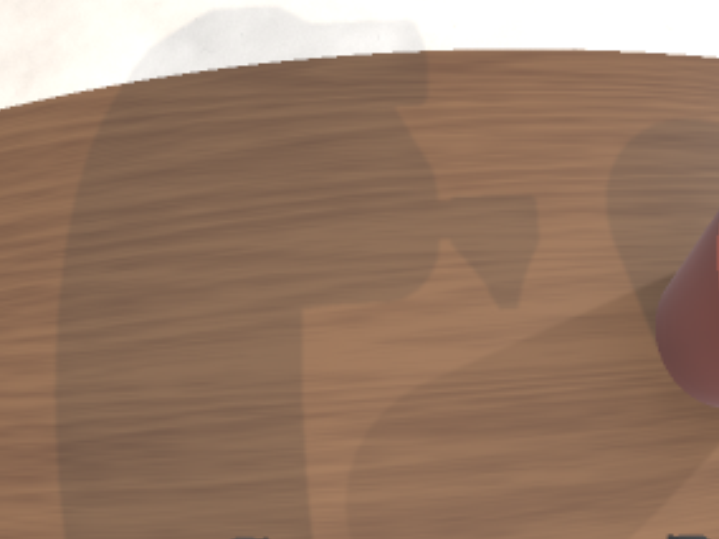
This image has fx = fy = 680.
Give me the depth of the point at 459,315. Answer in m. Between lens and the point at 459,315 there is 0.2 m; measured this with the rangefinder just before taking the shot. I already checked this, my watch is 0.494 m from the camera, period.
I'll go with the given 0.2 m.
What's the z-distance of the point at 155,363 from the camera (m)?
0.203 m from the camera.
